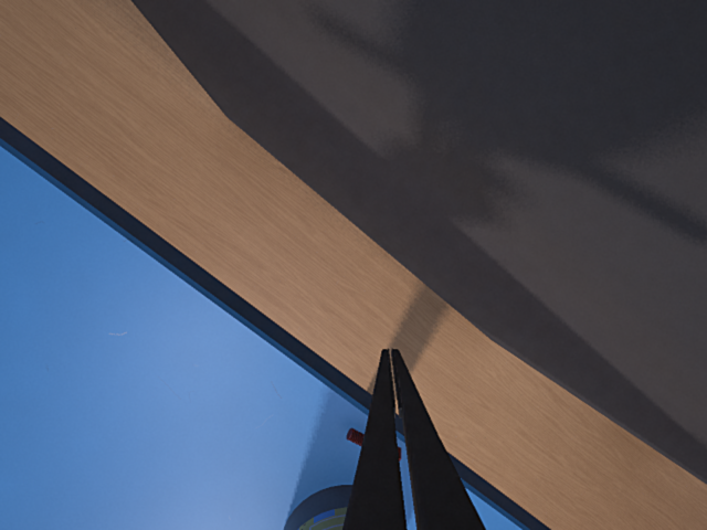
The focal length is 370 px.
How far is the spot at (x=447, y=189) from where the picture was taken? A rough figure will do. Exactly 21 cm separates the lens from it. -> 21 cm
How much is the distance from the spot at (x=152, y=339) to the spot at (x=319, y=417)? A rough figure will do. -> approximately 8 cm
